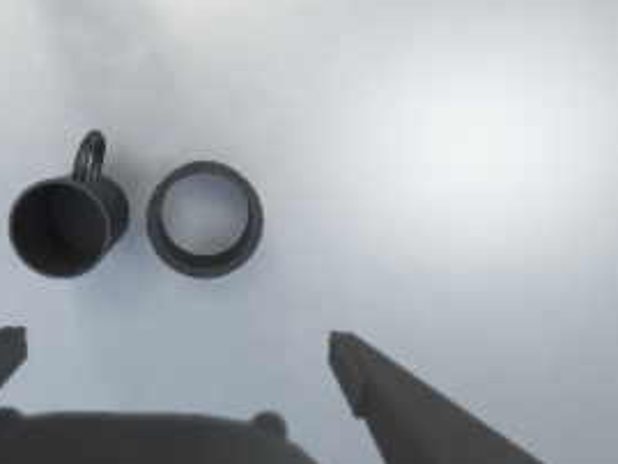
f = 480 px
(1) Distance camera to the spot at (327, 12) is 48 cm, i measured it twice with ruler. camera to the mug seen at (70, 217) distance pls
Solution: The depth is 45.4 cm.
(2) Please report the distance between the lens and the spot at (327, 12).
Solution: The stated value is 48 cm.
